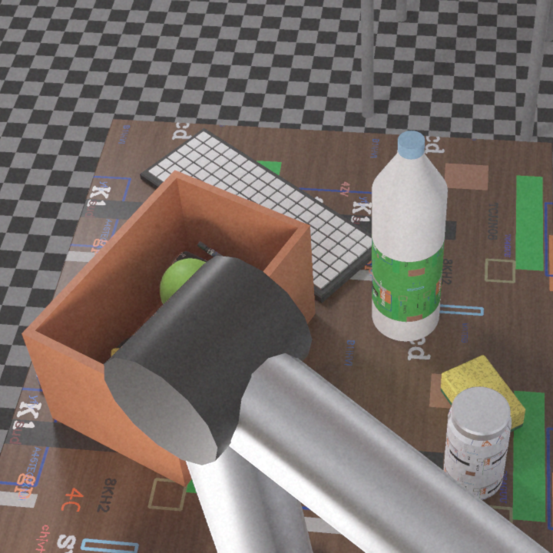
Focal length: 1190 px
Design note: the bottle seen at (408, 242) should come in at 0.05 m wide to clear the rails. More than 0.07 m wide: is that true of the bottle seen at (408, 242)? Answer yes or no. Yes
